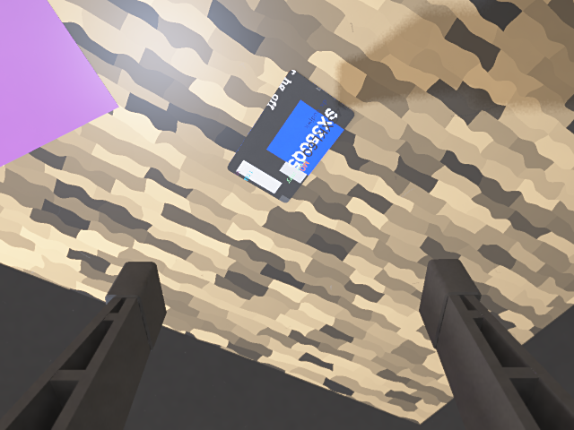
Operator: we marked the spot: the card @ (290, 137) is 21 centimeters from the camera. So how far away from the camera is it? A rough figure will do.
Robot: The depth of the card @ (290, 137) is 21 centimeters.
